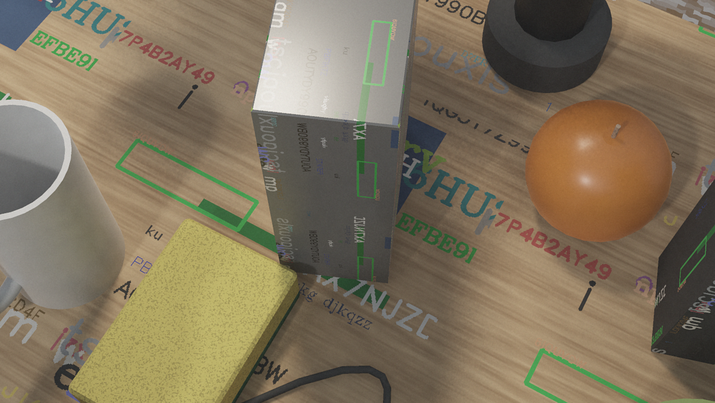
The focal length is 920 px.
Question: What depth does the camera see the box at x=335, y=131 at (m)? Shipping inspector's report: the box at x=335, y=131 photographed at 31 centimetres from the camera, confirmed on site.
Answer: 0.31 metres

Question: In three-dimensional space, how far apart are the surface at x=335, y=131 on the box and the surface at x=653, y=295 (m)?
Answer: 0.193 metres

